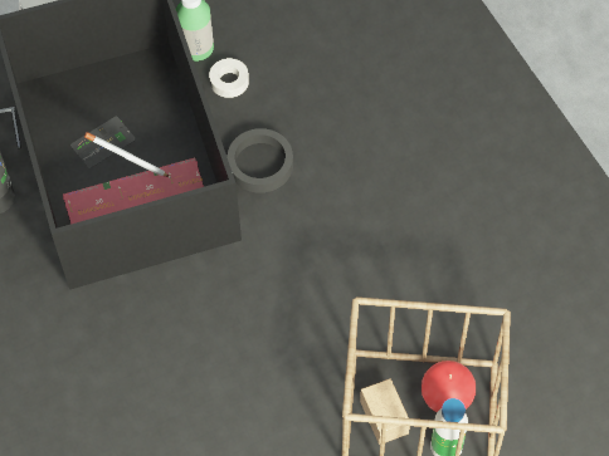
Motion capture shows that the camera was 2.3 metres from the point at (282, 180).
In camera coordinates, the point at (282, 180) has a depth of 2.3 metres.
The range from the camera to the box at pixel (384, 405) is 2.1 metres.
